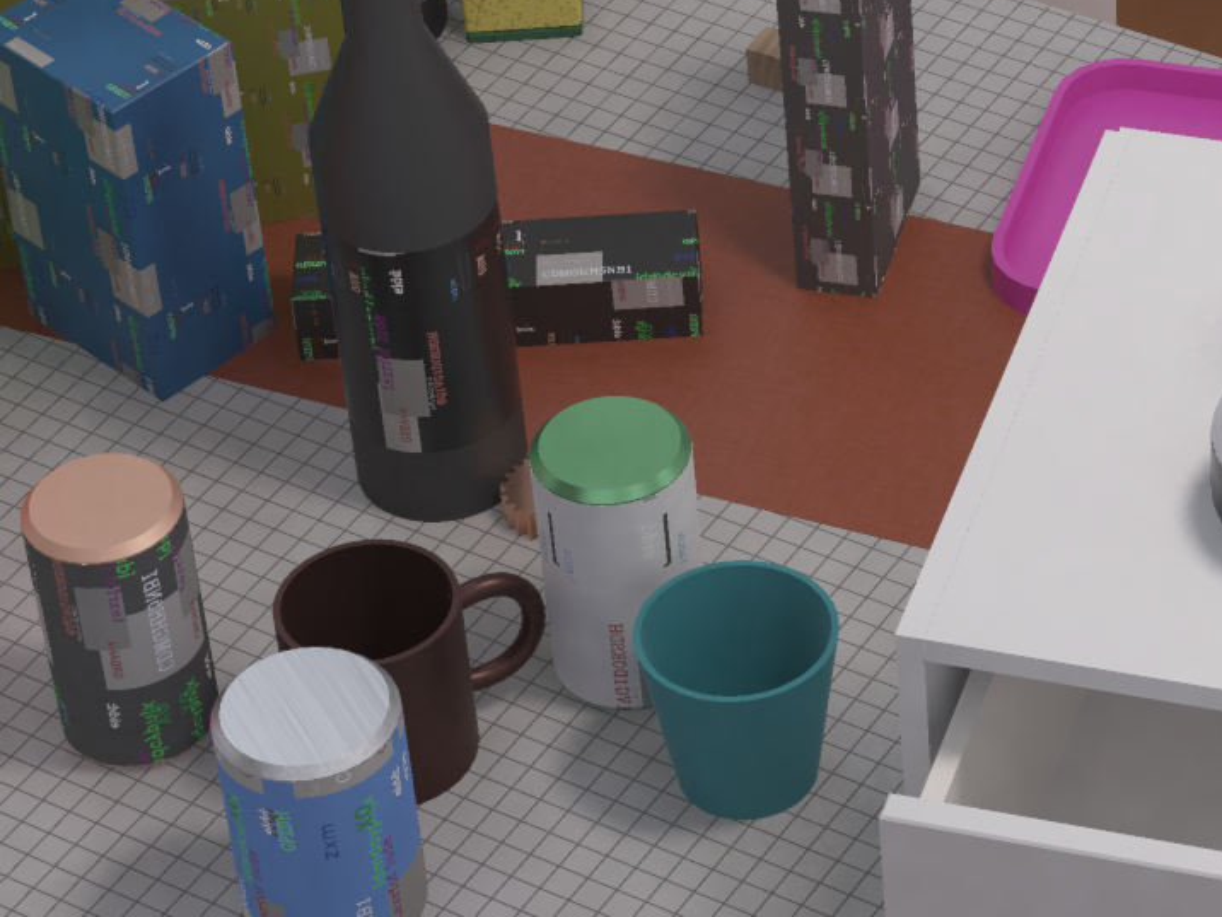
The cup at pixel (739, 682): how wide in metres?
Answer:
roughly 0.07 m
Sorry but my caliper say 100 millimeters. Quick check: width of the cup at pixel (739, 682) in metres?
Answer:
0.1 m
